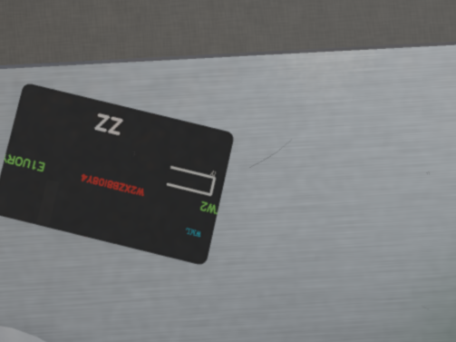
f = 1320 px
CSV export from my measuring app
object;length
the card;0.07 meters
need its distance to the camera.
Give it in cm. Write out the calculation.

Real size ≈ 7.0 cm (your figure)
Edge pixels: (7, 148), (219, 199)
Apparent size = √((219 − 7)² + (199 − 148)²) = 218 px
Depth = focal length × real size / apparent size = 1320 × 7.0 / 218 = 42.4 cm
